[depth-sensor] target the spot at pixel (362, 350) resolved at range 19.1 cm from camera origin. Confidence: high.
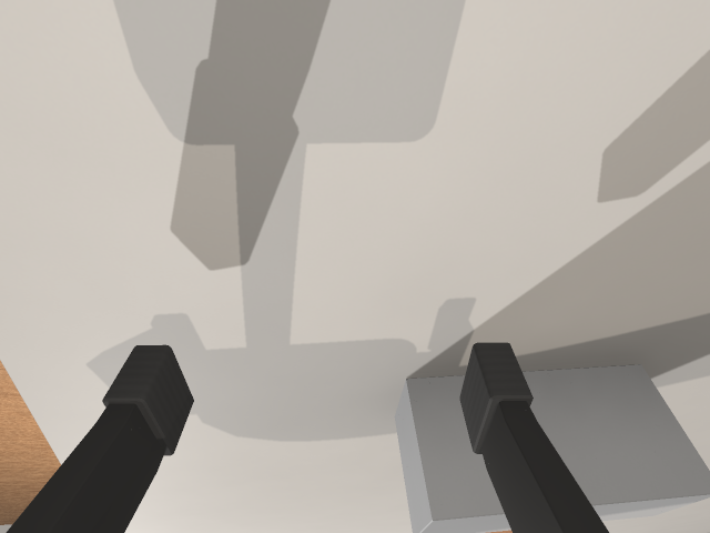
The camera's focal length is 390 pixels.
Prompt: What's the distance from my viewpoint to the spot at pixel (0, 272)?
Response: 13.2 cm.

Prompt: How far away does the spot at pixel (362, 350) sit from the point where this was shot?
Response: 19.1 cm.

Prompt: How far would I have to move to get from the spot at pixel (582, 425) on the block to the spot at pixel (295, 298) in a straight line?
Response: 16.8 cm.

